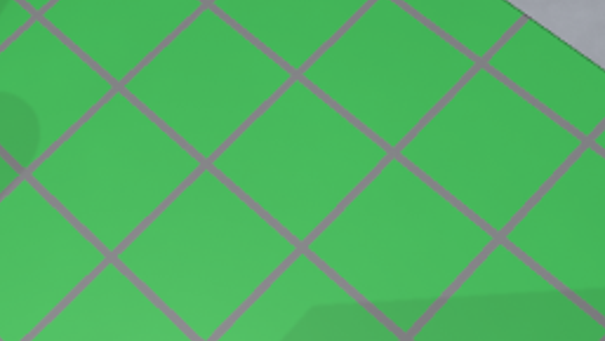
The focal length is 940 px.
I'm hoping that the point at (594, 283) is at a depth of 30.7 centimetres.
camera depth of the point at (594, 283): 27.2 centimetres
